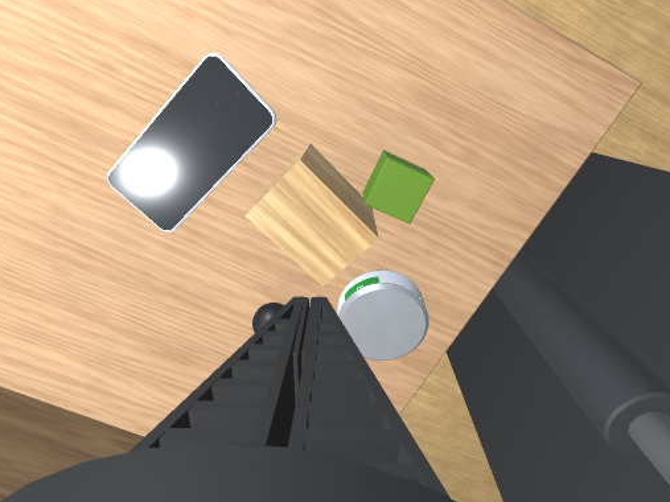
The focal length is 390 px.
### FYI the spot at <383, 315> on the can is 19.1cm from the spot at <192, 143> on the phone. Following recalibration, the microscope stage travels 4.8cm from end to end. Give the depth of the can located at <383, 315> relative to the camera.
It's 30.2cm away.

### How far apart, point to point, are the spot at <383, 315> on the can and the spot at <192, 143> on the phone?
I'll go with the given 19.1cm.

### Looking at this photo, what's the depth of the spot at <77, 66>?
Depth: 26.6cm.

